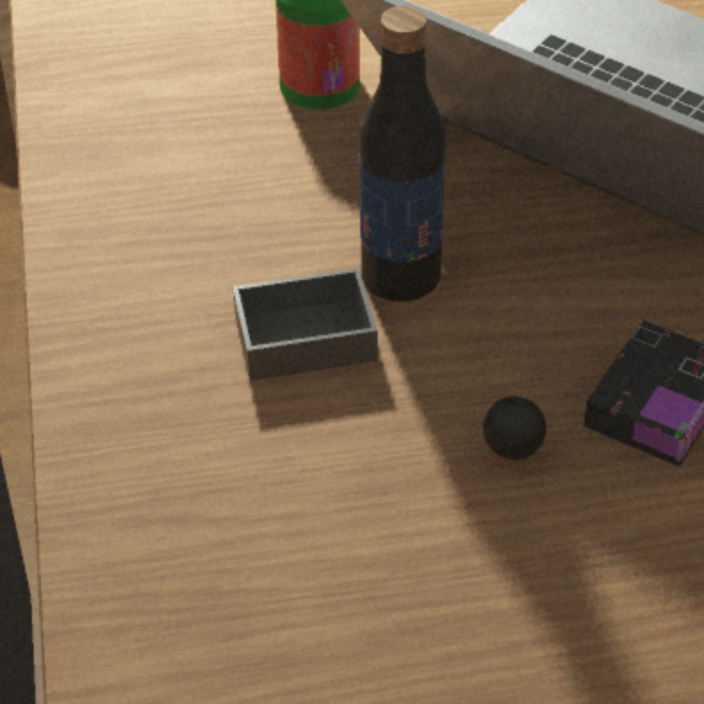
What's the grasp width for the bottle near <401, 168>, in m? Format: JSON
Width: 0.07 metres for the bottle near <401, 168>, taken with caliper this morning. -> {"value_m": 0.07}
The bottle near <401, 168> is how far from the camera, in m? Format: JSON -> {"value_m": 1.51}
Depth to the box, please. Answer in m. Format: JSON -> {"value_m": 1.5}
